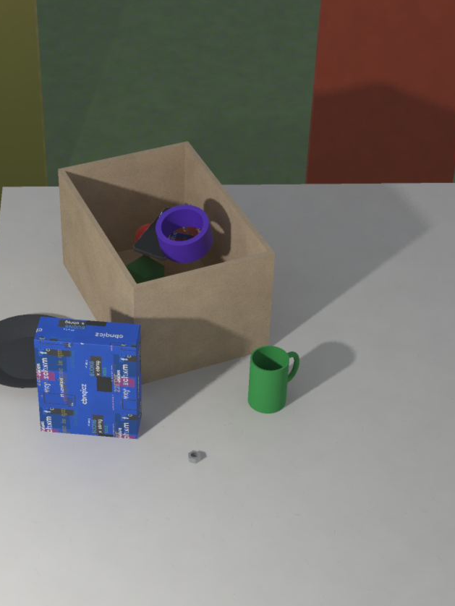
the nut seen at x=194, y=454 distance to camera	2.3 m
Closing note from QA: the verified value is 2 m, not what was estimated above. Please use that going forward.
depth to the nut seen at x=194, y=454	2 m
